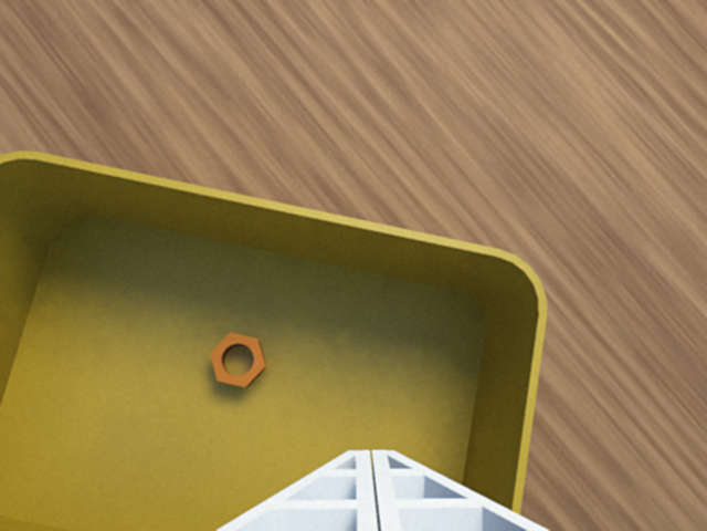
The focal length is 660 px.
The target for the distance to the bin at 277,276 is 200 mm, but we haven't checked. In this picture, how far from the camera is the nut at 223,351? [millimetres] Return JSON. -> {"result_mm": 213}
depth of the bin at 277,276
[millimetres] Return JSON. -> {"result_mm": 228}
